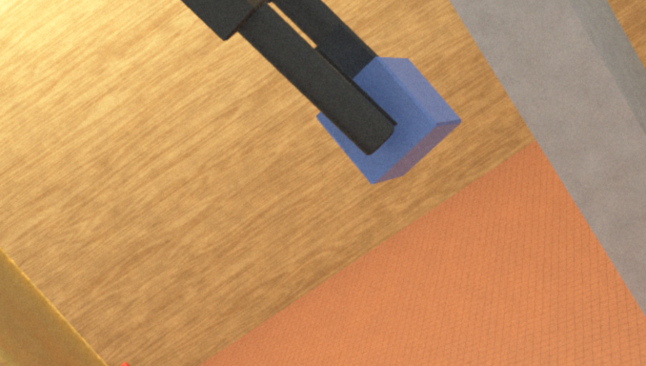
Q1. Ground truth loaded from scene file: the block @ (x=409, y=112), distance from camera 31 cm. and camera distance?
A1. 31 cm

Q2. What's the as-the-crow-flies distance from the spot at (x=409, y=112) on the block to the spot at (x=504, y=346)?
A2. 178.5 cm

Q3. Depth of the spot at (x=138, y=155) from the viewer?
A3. 259.5 cm

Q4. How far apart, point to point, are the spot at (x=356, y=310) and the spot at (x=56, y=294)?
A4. 81.9 cm

